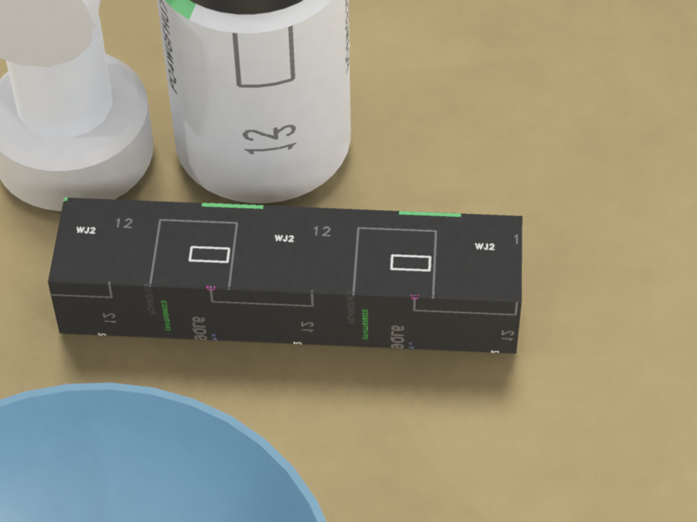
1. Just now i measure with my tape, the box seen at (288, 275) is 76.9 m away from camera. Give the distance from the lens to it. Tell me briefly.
Roughly 76.9 centimeters. The 76.9 m figure must have the wrong number or unit.
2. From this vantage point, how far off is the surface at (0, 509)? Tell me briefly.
That's 72.3 centimeters.
